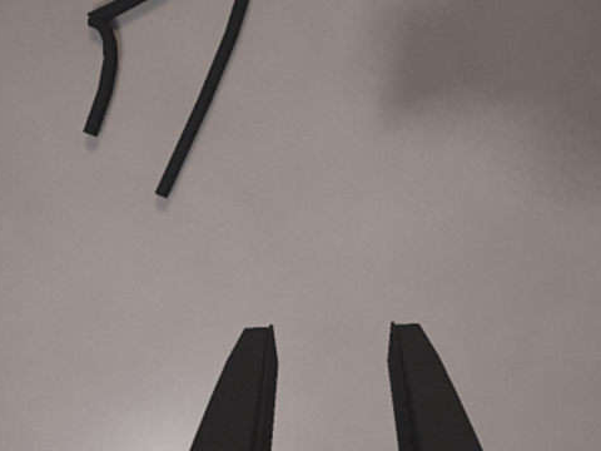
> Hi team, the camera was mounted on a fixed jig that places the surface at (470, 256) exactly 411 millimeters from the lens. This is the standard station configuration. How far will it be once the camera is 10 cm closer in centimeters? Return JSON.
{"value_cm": 31.1}
